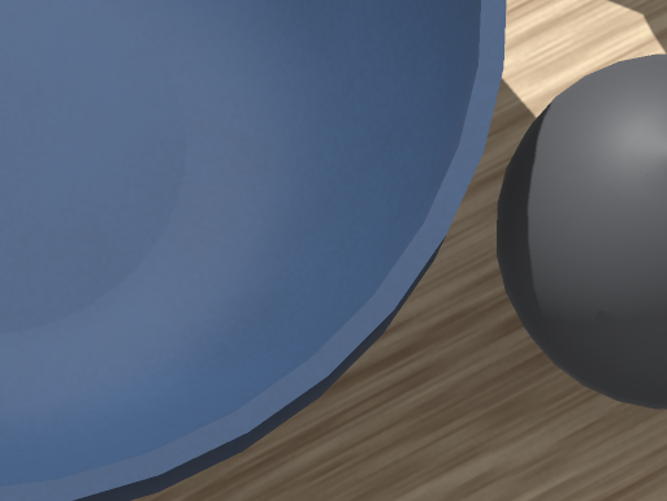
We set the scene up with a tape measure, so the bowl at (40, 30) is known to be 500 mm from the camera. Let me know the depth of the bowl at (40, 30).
500 mm.
